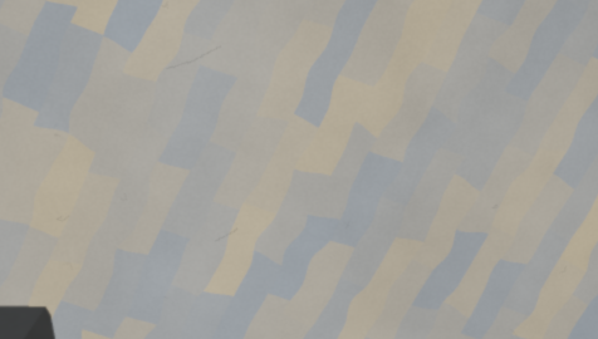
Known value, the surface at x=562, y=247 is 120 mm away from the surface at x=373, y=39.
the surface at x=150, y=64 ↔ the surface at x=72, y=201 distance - 60 mm
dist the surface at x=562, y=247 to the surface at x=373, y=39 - 120 mm
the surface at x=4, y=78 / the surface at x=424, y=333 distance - 191 mm
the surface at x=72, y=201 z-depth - 371 mm
